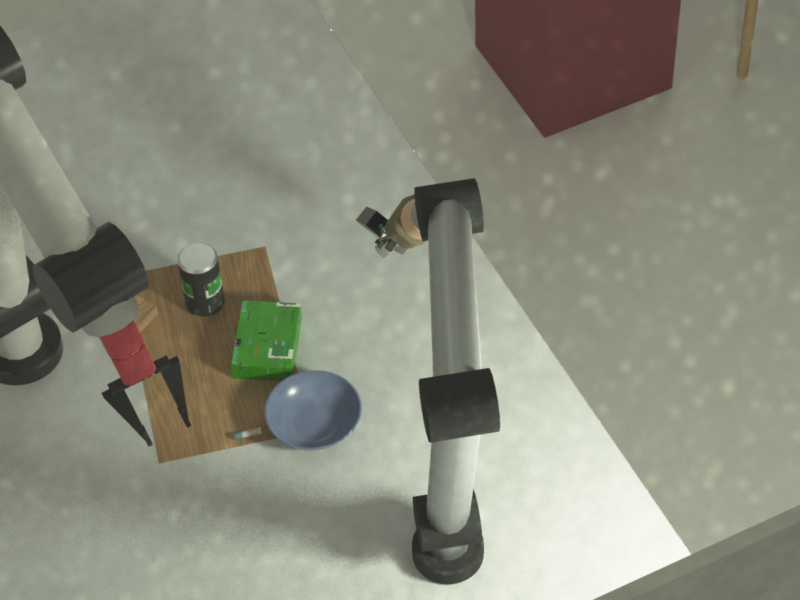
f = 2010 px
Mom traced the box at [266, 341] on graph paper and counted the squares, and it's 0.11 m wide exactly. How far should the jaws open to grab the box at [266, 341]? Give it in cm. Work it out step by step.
Real size = 11.0 cm (given)
Answer: 11.0 cm
